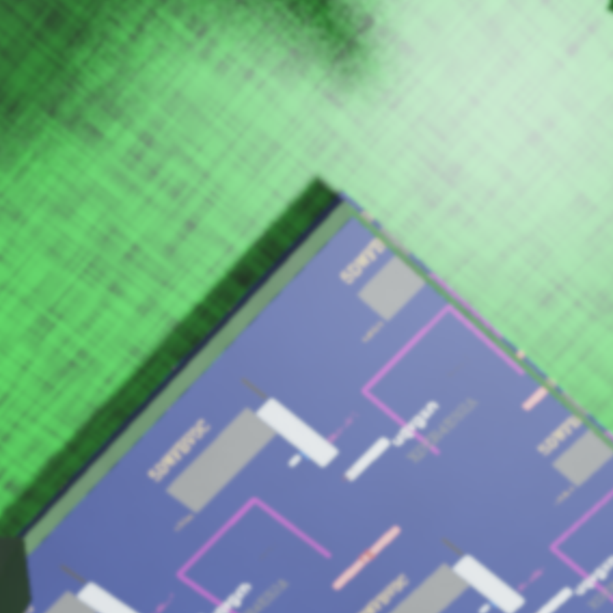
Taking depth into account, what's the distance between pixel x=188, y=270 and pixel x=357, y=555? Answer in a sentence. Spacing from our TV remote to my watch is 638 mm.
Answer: I get 86 mm.
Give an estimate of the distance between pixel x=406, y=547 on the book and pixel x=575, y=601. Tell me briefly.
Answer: Around 51 mm.
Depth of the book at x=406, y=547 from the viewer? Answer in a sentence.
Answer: Its depth is about 295 mm.
